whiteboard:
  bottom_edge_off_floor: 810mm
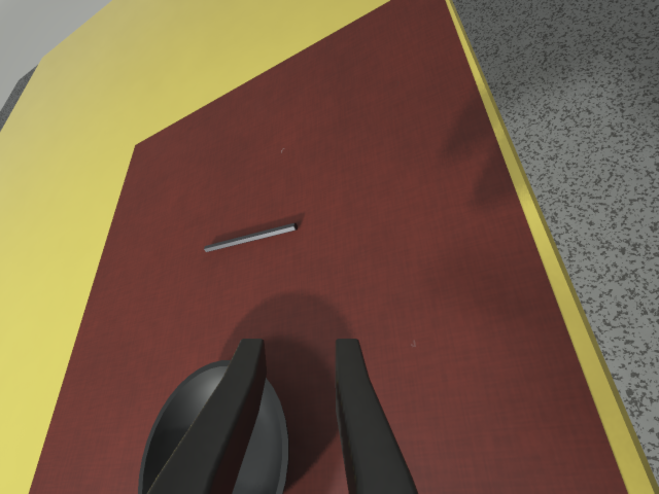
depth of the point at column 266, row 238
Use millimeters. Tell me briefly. 251mm.
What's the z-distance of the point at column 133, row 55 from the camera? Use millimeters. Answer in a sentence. That's 565mm.
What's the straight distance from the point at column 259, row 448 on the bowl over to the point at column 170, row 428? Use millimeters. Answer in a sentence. My estimate is 53mm.
